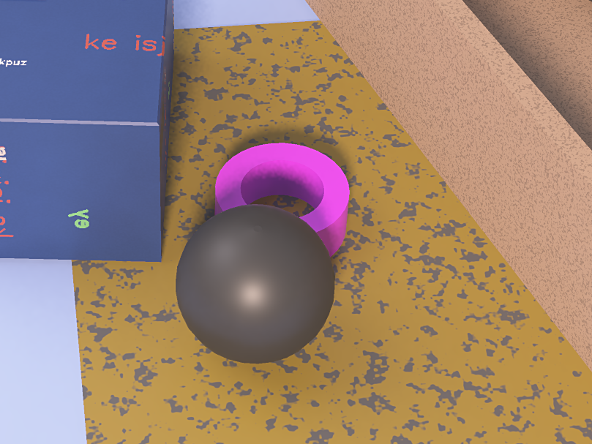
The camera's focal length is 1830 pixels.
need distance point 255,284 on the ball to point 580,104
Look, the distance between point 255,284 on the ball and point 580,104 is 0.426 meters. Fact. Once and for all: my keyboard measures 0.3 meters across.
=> 0.426 meters.
